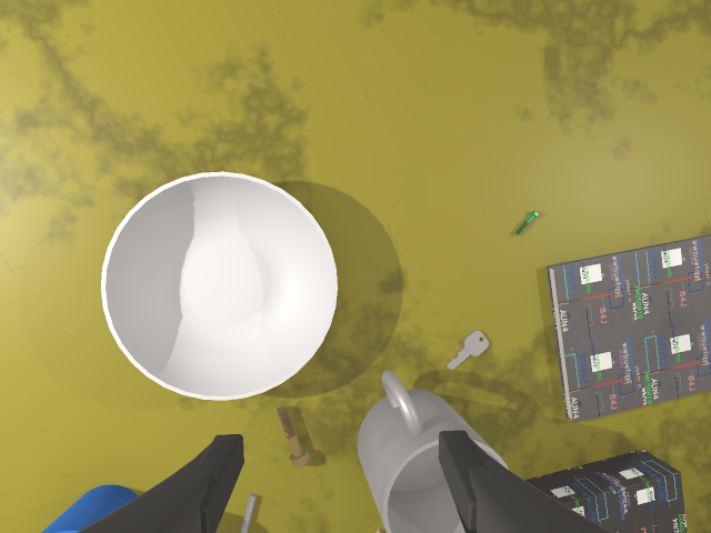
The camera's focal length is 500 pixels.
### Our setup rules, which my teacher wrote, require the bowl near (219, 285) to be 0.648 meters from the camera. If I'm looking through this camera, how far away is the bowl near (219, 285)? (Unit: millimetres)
391

